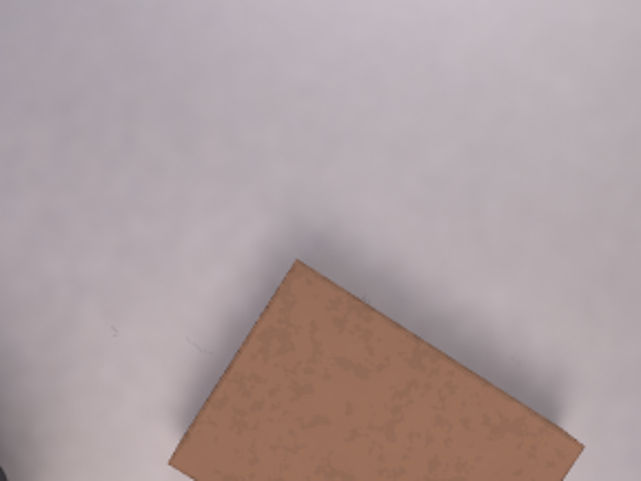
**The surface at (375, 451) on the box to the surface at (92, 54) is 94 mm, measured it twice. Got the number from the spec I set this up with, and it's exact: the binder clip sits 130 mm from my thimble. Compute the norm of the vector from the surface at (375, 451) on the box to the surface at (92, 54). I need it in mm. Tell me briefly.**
Straight line: 94 mm.

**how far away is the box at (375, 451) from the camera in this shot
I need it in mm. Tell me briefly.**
Depth: 194 mm.

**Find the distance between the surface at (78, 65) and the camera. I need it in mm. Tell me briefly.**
That's 211 mm.

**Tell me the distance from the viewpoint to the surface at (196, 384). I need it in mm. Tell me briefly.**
That's 212 mm.

